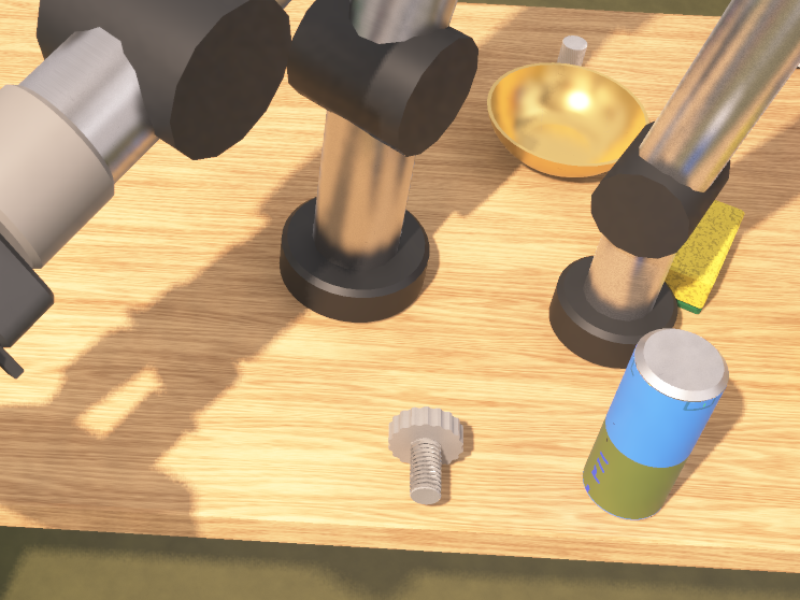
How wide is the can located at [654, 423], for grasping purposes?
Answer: 51 millimeters
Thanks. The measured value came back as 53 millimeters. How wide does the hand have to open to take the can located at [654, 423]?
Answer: 53 millimeters
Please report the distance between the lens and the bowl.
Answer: 1076 millimeters
